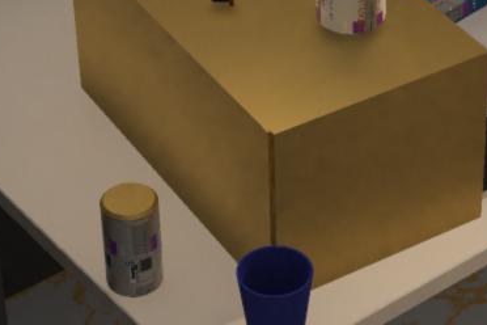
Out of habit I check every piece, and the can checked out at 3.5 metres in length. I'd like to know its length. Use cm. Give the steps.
3.5 metres can't be right, so I'll go by the picture.
Depth ≈ 213.6 cm
Opposite edges: (127, 182), (137, 296)
Apparent size = √((137 − 127)² + (296 − 182)²) = 114 px
Focal length ≈ 1880 px
True size = depth × apparent size ÷ focal length = 213.6 × 114 ÷ 1880 = 13.0 cm
